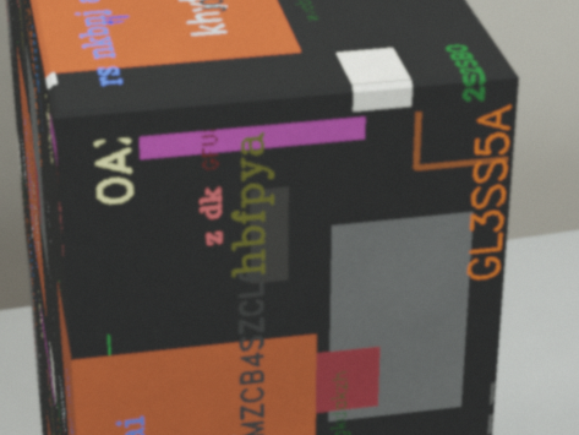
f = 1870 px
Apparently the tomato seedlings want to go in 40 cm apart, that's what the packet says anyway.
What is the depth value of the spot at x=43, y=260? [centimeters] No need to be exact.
36 cm
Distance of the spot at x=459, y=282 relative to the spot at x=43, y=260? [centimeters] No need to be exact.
10 cm
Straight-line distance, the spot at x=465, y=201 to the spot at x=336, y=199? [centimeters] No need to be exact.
2 cm
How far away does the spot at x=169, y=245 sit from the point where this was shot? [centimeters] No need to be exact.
28 cm
